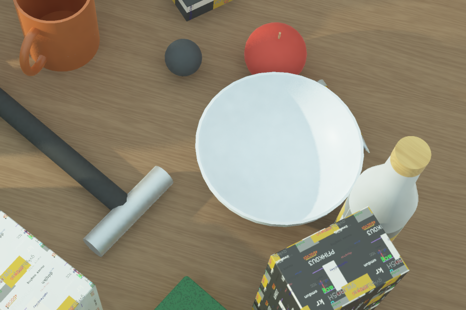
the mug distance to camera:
0.878 m.
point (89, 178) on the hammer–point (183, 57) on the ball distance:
0.172 m.
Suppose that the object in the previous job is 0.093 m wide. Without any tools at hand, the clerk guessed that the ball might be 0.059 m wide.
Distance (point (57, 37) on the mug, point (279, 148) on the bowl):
0.271 m.
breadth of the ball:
0.042 m.
